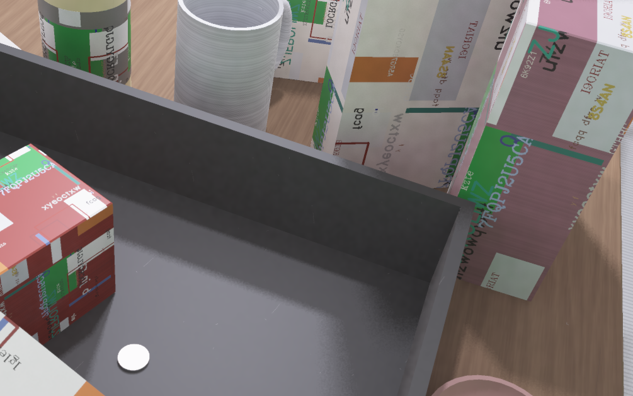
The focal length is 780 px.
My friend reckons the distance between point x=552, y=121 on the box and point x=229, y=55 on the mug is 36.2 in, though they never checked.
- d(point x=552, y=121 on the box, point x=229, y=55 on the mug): 8.6 in.
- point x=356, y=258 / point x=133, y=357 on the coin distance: 6.5 in.
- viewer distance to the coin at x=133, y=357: 17.5 in.
